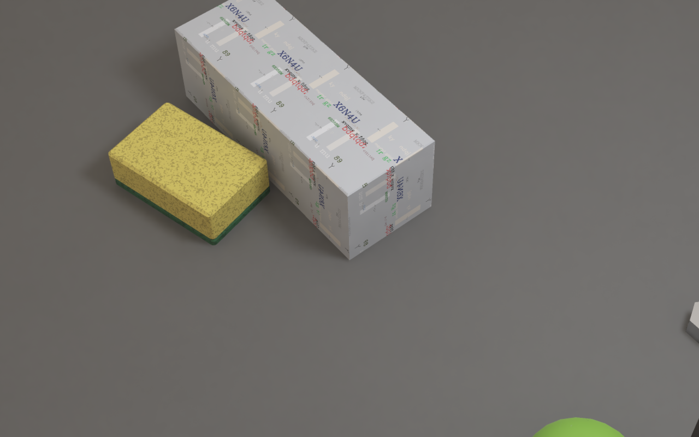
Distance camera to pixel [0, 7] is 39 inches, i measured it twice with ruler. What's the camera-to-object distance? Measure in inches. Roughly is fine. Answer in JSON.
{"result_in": 39}
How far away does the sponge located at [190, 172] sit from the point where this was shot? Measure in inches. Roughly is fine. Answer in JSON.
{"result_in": 33}
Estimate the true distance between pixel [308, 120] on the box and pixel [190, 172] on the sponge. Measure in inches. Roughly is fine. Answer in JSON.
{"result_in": 4}
